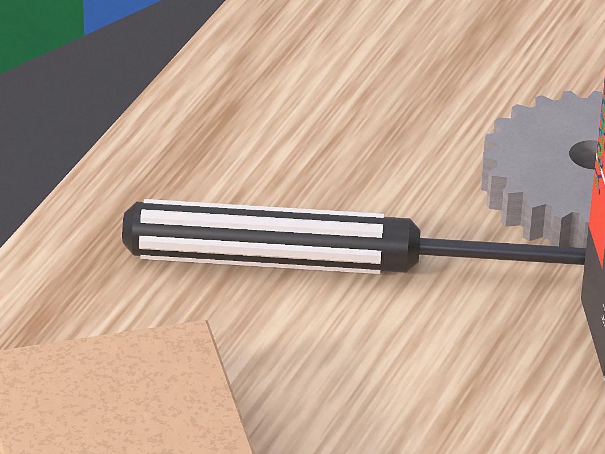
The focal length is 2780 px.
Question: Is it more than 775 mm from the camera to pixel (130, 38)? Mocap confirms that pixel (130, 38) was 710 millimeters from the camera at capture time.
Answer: No.

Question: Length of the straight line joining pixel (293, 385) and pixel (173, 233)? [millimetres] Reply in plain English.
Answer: 49 mm

